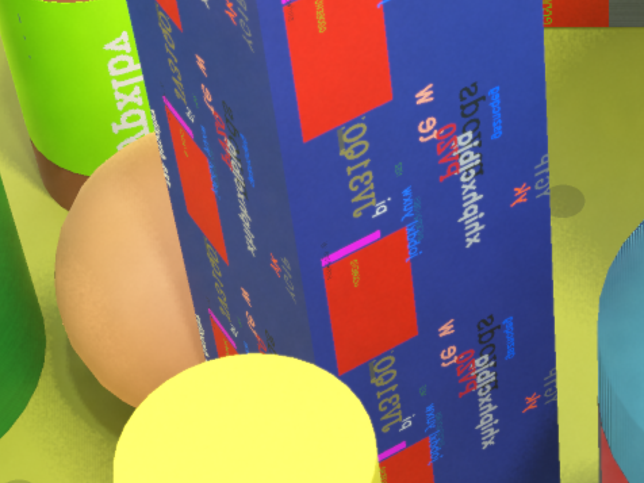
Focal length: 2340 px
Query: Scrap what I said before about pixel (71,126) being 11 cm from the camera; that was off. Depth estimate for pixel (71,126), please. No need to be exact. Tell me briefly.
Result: Estimated at 47 cm.
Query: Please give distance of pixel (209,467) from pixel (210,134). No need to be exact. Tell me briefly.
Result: Just about 8 cm.
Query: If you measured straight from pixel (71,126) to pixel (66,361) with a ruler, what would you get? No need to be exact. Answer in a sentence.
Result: I'd say 5 cm.
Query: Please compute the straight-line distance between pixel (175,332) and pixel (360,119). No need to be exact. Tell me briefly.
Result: ~11 cm
